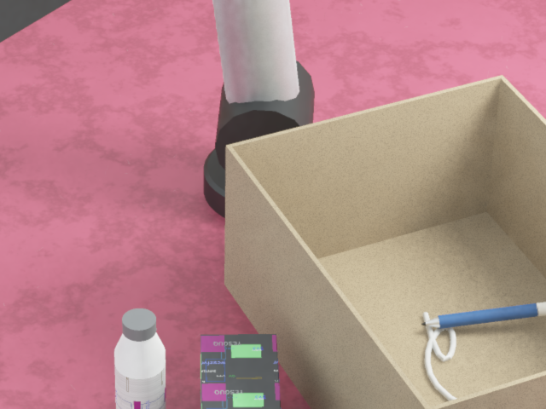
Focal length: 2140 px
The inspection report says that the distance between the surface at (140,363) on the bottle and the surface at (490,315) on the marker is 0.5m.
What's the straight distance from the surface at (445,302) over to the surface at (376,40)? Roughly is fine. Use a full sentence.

The vector from the surface at (445,302) to the surface at (376,40) has a length of 0.6m.

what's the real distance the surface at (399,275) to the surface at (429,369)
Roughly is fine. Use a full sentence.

The distance from the surface at (399,275) to the surface at (429,369) is 0.2m.

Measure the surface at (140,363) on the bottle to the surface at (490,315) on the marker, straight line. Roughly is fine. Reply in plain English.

Straight-line distance, the surface at (140,363) on the bottle to the surface at (490,315) on the marker: 0.5m.

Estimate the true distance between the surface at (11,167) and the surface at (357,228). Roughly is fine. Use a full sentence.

The straight-line distance between the surface at (11,167) and the surface at (357,228) is 0.5m.

